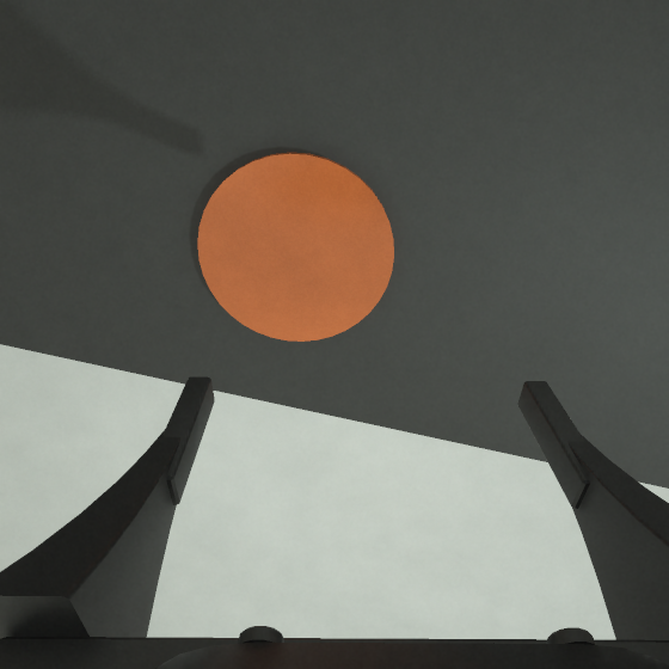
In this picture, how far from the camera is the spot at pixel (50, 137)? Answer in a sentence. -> Relative to the camera, the spot at pixel (50, 137) sits at a depth of 176 mm.
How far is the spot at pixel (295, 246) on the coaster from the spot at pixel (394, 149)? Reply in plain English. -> Straight-line distance, the spot at pixel (295, 246) on the coaster to the spot at pixel (394, 149): 56 mm.
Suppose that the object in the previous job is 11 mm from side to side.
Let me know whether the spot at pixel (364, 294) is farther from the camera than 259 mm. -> No.
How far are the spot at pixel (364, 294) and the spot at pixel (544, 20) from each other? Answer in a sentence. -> Measured point to point, the spot at pixel (364, 294) and the spot at pixel (544, 20) are 120 mm apart.
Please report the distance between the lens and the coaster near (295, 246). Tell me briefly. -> The coaster near (295, 246) is at a depth of 195 mm.
